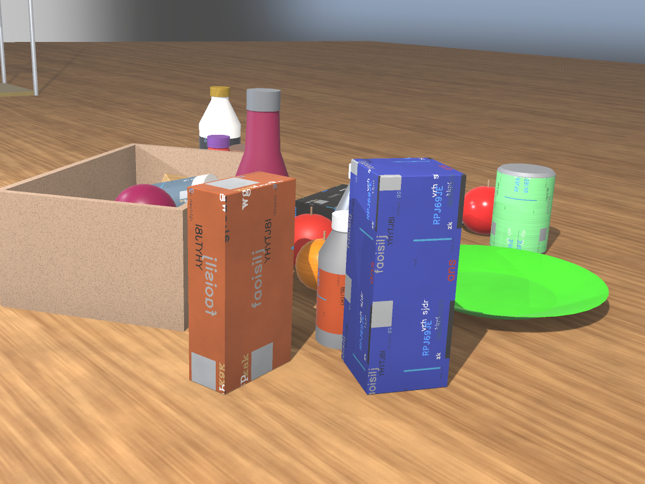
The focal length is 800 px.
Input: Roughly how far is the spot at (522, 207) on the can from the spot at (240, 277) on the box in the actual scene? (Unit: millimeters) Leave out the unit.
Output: 508
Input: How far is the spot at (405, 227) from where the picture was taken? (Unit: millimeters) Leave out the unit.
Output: 620
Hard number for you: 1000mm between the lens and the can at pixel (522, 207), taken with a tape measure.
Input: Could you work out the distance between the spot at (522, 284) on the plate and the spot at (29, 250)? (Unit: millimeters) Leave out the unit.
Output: 529
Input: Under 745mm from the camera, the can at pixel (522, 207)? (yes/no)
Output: no
